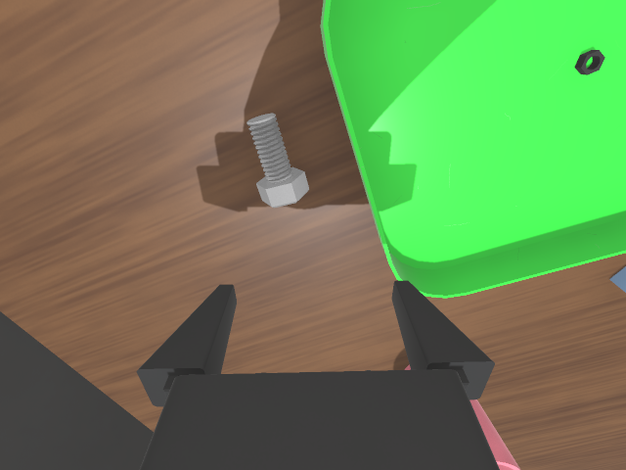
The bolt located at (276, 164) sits 175 millimeters from the camera.
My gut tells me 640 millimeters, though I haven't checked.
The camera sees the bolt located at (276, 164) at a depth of 175 millimeters.
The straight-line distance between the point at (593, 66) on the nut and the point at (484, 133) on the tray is 56 millimeters.
